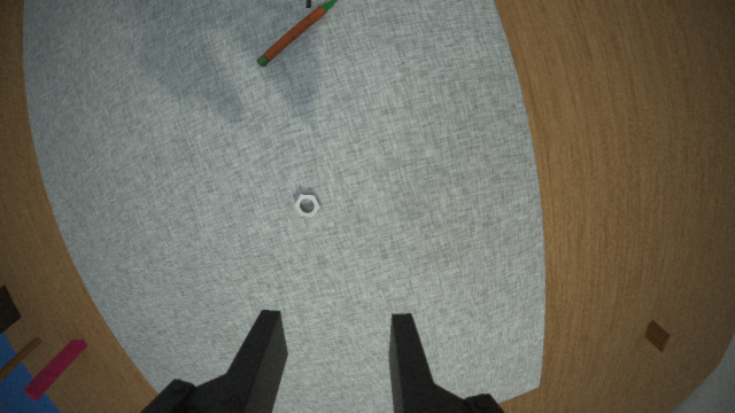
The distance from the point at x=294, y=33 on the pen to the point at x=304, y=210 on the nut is 6 in.
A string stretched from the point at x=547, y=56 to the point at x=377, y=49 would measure 39.1 in.
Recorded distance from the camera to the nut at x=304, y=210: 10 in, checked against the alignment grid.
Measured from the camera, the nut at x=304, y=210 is 10 in away.
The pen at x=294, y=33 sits 8.3 in from the camera.
